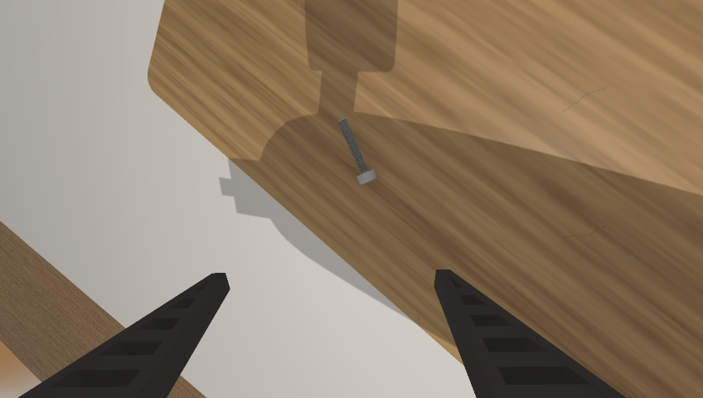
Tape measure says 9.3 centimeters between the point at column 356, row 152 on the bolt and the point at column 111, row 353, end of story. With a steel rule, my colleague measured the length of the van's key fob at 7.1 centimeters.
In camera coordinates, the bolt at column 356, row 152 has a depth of 10.8 centimeters.
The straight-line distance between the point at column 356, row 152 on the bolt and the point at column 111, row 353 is 9.3 centimeters.
